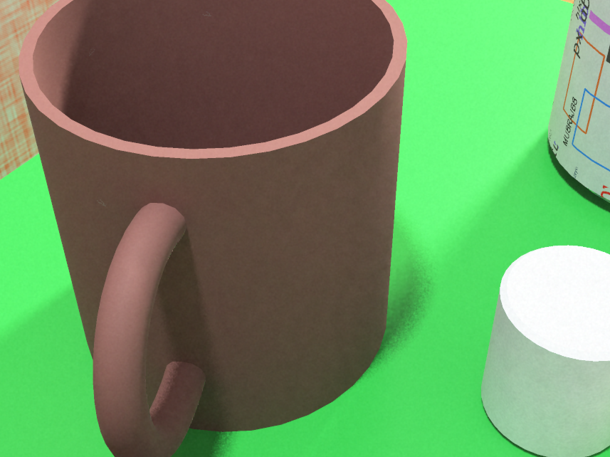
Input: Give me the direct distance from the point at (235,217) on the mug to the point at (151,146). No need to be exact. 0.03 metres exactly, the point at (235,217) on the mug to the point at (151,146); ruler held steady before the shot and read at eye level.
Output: 0.03 metres
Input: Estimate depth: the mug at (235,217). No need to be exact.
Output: 0.25 metres
